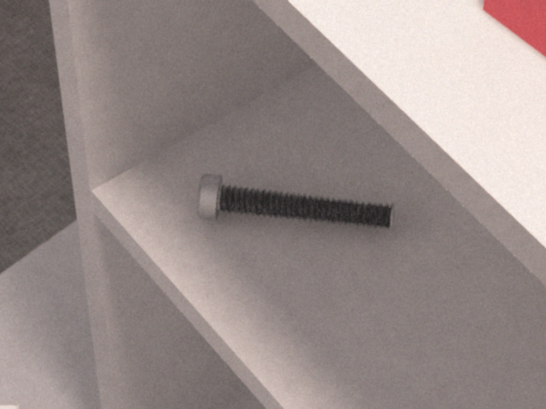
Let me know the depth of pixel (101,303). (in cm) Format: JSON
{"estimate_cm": 71.7}
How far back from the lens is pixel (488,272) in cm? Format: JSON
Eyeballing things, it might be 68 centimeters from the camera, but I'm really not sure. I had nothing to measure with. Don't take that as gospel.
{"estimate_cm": 64.1}
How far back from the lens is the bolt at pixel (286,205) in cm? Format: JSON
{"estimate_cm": 64.3}
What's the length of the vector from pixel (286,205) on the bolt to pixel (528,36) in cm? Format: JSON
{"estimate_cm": 20.4}
